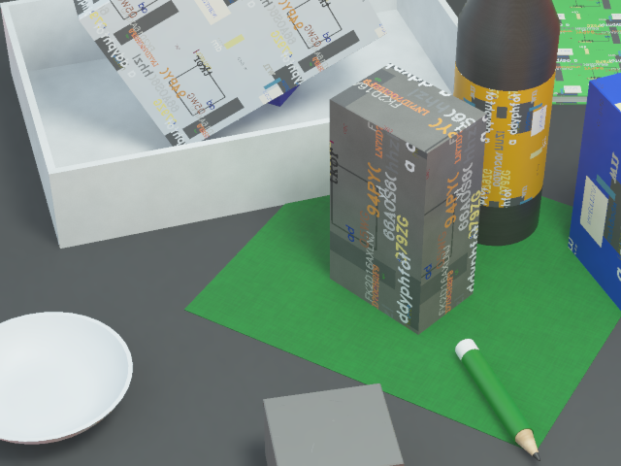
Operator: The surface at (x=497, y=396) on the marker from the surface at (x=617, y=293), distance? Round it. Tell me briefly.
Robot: My estimate is 15 centimeters.
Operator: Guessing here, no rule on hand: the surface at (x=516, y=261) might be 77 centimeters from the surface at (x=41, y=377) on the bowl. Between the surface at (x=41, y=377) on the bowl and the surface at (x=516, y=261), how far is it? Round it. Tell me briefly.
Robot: Straight line: 38 centimeters.
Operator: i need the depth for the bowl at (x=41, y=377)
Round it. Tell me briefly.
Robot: The camera is 111 centimeters from the bowl at (x=41, y=377).
